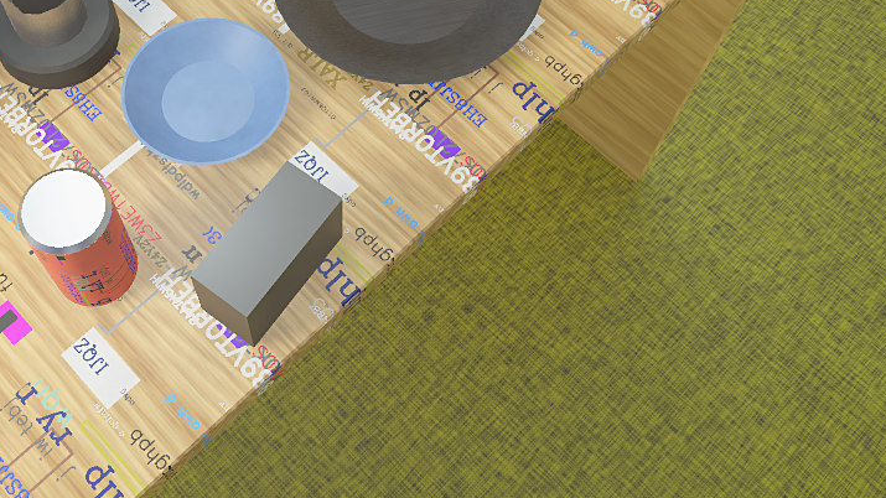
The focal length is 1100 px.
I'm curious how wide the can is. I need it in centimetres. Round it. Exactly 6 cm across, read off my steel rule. 6
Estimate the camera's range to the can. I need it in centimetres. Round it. 72
